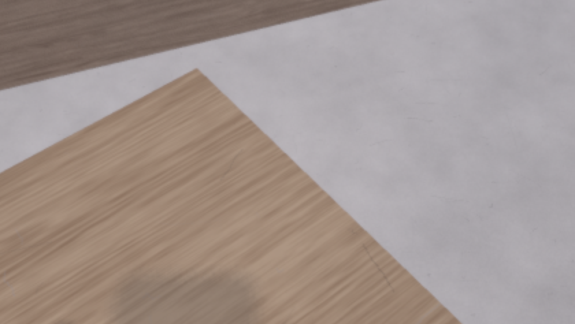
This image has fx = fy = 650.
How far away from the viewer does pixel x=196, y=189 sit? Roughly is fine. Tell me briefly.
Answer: The camera is separated from pixel x=196, y=189 by 32 centimeters.
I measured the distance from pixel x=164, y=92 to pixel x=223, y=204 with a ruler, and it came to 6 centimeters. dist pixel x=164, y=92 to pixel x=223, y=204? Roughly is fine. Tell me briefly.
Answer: The straight-line distance between pixel x=164, y=92 and pixel x=223, y=204 is 6 centimeters.
